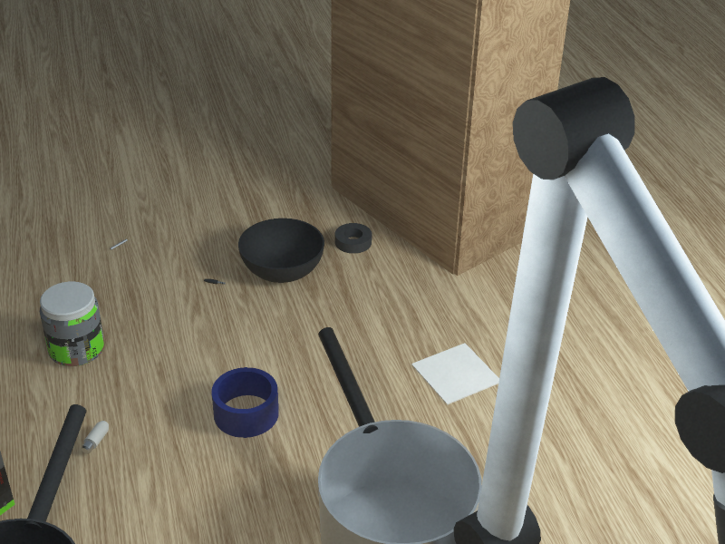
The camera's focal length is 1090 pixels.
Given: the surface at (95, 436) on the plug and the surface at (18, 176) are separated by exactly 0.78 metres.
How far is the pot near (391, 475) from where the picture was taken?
Approx. 1.55 metres
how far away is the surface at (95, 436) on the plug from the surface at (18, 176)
0.78 metres
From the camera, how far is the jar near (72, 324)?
Approx. 1.68 metres
